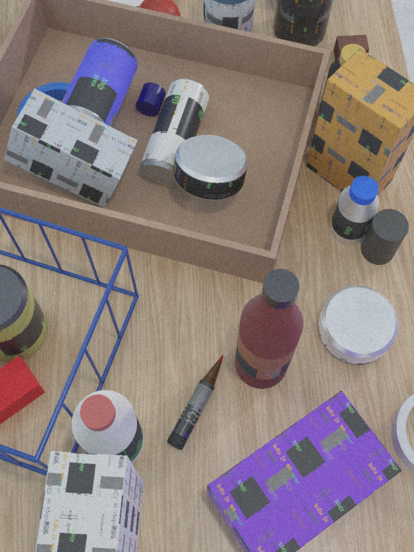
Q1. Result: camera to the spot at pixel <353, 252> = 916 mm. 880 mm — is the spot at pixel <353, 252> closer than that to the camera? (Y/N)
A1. N

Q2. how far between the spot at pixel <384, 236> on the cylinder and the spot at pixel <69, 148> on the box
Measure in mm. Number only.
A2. 395

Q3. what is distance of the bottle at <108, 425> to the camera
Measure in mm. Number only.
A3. 676

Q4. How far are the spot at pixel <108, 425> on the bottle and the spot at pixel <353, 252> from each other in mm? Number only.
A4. 409

